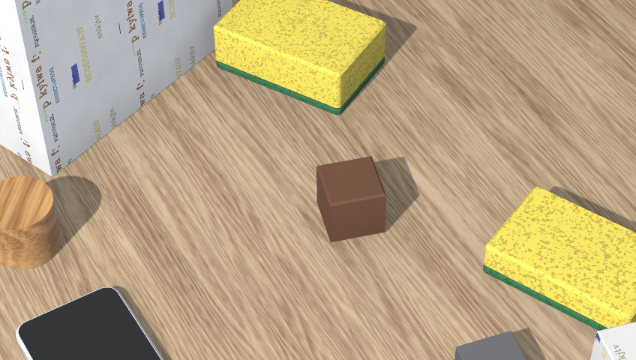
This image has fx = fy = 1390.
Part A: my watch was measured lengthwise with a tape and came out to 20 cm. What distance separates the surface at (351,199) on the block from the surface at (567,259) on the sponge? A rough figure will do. 14 cm.
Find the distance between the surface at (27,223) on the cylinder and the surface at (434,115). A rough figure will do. 31 cm.
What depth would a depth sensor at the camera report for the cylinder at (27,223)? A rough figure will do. 90 cm.
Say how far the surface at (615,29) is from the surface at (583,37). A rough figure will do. 3 cm.
